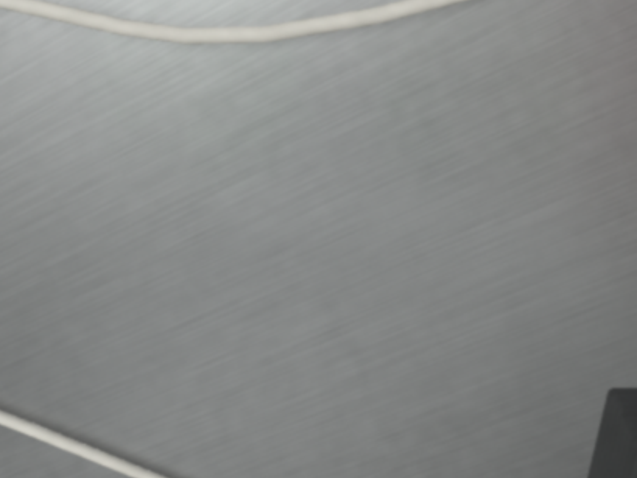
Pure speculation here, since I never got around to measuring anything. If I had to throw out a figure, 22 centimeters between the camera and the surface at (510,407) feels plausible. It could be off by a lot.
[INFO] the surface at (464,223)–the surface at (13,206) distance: 12 centimeters
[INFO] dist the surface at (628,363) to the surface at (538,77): 9 centimeters
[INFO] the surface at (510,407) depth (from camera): 21 centimeters
